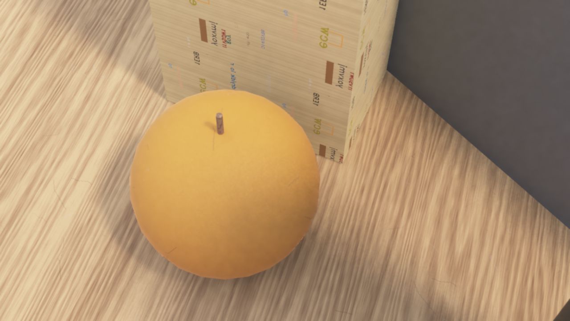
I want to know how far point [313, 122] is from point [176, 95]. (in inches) 3 inches
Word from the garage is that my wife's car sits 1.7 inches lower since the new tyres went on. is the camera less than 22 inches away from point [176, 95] yes
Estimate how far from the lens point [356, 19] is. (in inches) 11 inches
